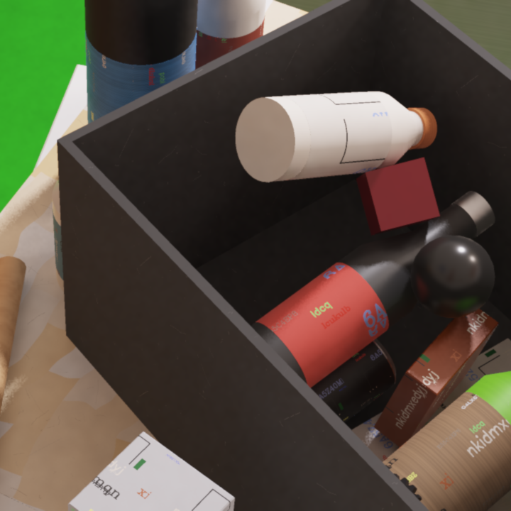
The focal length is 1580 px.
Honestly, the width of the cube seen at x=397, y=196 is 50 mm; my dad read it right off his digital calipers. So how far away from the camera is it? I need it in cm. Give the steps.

Physical size ≈ 5.0 cm (your figure)
Edges: (363, 205), (431, 187)
Size in the image = √((431 - 363)² + (205 - 187)²) = 70 px
Distance = focal length · physical size / size in the image = 1580 · 5.0 / 70 = 112.9 cm
